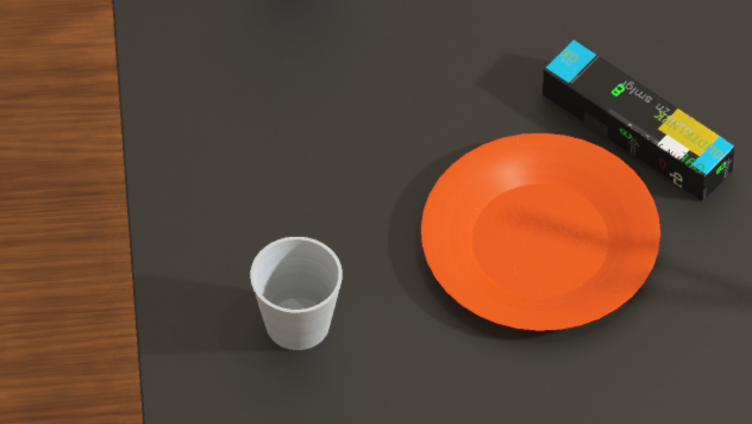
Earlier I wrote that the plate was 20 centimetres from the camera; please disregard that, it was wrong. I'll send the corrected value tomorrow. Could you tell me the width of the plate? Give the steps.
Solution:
Distance from the camera ~ 554.0 cm
Edge pixels: (421, 231), (659, 231)
Size in the image = 659 - 421 = 238 px
Focal length ~ 6200 px
Actual size = distance from the camera * size in the image / focal length = 554.0 * 238 / 6200 = 21.3 cm
